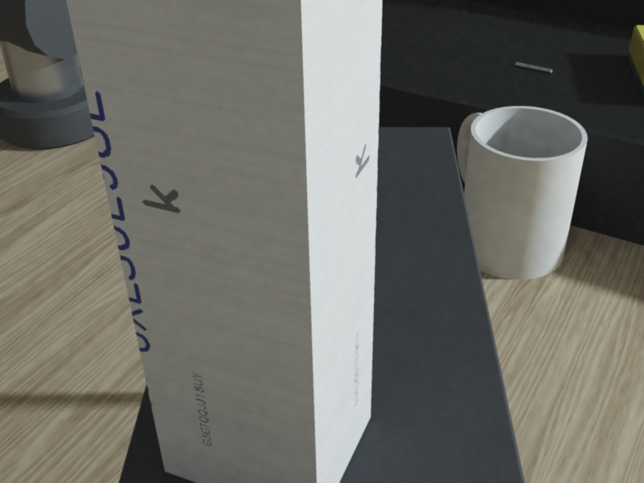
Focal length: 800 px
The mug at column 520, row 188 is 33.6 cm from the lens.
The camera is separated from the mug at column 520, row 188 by 33.6 cm.
